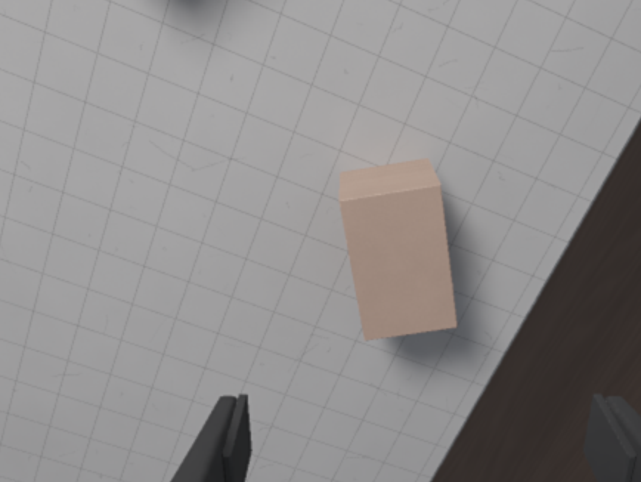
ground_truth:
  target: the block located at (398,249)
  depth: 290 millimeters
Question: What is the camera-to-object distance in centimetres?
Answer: 29 centimeters.

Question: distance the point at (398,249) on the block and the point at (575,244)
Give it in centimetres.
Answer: 106.4 centimeters.

